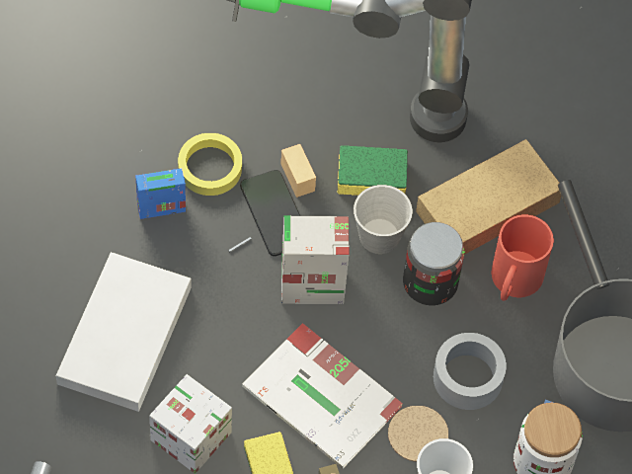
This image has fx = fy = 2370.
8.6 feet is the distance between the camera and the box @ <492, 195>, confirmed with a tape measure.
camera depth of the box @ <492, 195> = 8.6 feet
